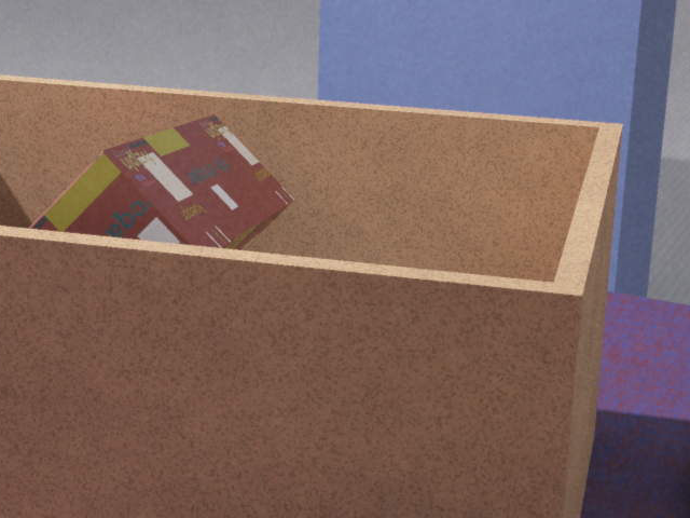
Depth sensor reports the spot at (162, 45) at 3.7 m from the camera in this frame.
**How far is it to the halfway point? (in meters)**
1.85 m.

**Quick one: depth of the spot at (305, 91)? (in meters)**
3.275 m.

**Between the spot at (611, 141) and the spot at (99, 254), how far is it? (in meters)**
0.207 m.

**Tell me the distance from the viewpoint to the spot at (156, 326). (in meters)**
0.422 m.

